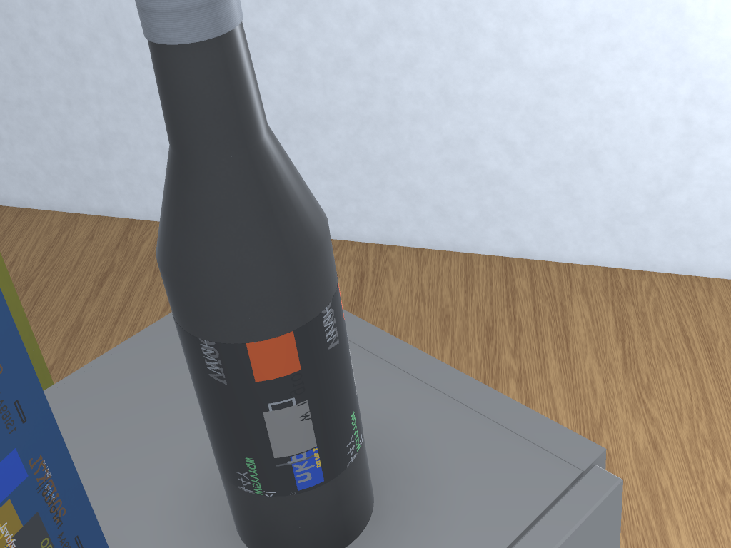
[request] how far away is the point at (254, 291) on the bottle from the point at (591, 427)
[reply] ~241 cm.
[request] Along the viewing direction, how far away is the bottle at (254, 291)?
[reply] ~30.9 cm.
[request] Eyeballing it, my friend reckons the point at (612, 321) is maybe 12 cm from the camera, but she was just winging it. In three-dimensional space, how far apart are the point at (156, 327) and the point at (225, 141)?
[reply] ~25.4 cm.
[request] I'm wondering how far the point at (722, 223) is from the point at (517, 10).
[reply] ~90.4 cm.
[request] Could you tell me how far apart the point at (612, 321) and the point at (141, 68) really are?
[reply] ~180.1 cm.
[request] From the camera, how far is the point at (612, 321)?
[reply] ~294.1 cm.
